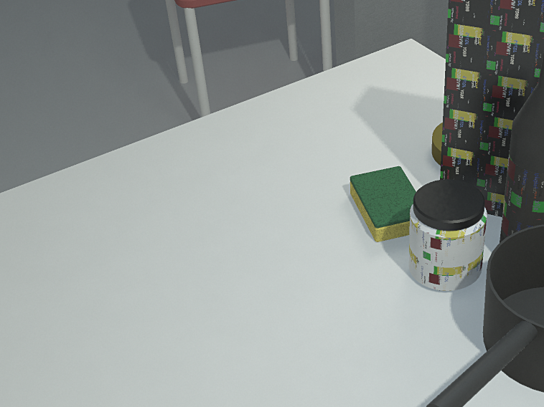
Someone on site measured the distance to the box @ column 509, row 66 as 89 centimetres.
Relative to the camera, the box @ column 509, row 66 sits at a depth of 89 centimetres.
